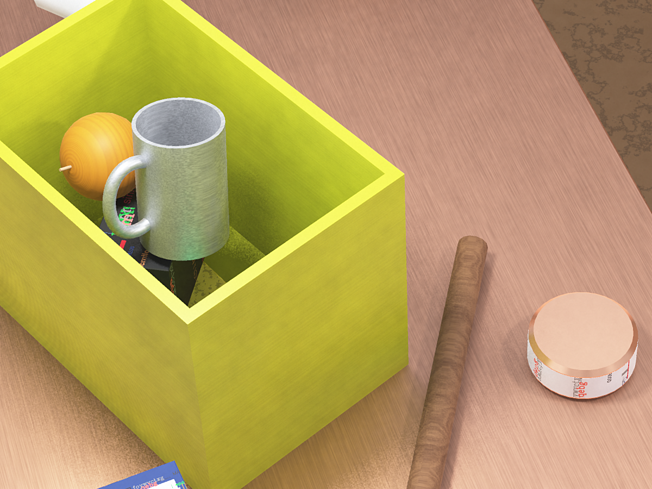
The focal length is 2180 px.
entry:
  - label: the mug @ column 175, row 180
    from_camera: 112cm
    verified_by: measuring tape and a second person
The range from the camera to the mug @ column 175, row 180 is 112cm.
